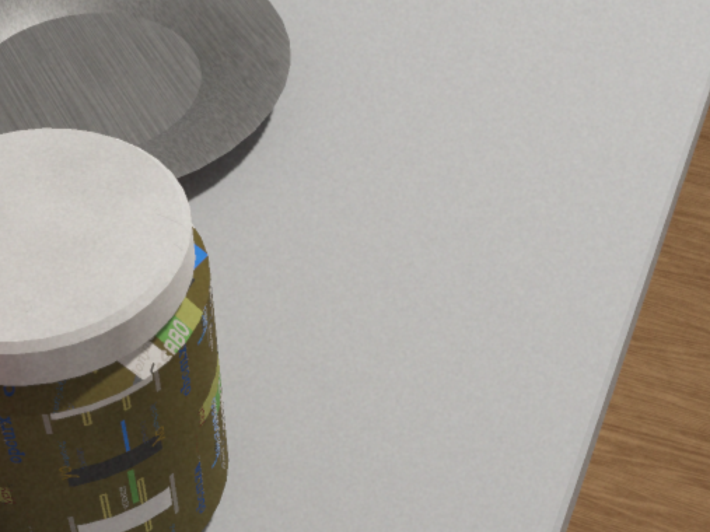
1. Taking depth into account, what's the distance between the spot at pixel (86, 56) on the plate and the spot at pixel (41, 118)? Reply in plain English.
Looks like 40 mm.
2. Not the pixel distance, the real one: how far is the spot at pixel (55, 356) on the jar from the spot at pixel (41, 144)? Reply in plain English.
Roughly 69 mm.
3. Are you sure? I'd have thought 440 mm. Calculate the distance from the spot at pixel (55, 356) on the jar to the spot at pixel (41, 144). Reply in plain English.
My estimate is 69 mm.
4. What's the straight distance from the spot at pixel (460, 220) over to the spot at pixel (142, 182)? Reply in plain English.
Approximately 167 mm.
